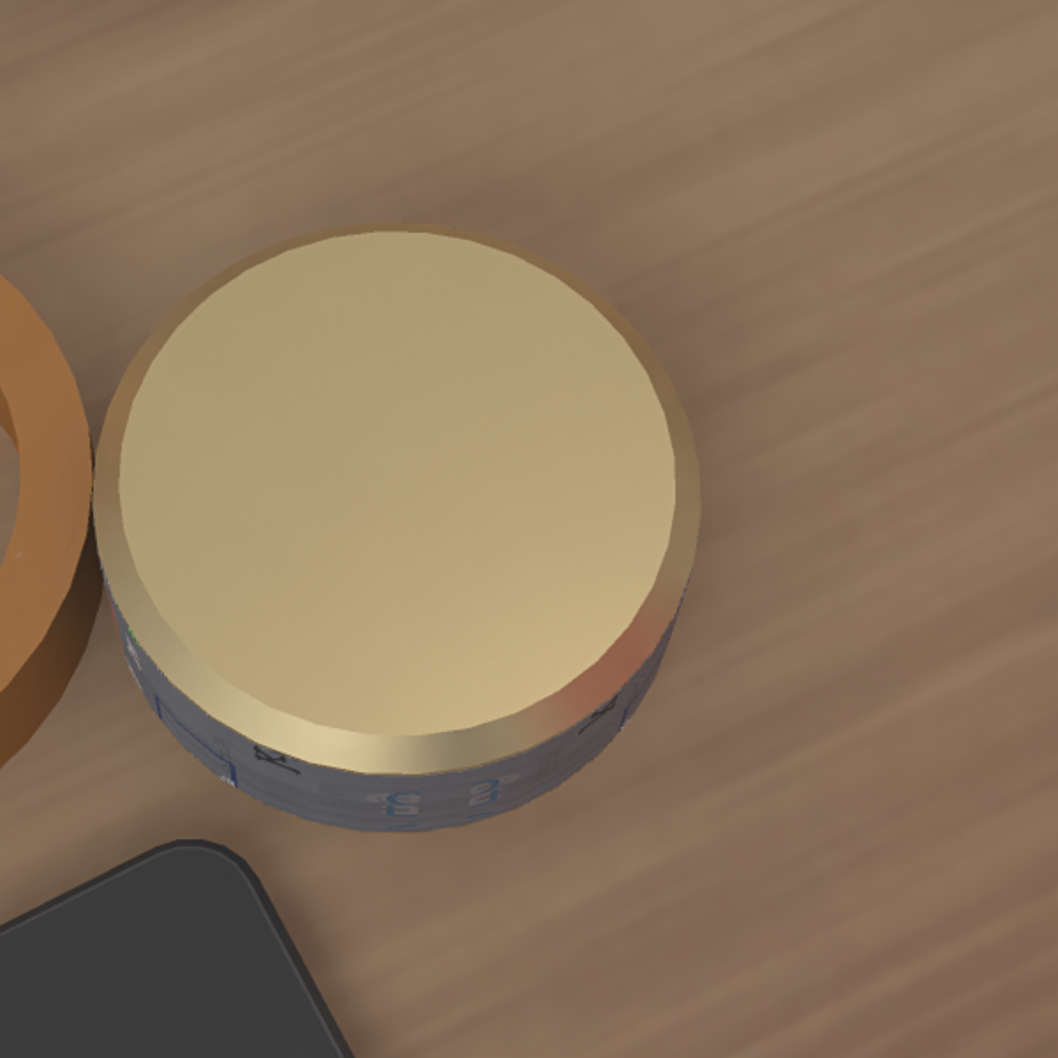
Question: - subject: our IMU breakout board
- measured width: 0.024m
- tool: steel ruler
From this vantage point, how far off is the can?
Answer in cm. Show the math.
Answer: True span ≈ 8.4 cm
Endpoints: (102, 430), (675, 620)
Apparent span = √((675 - 102)² + (620 - 430)²) = 604 px
Focal length ≈ 2520 px
Depth = focal length · true span / apparent span = 2520 · 8.4 / 604 = 35.0 cm
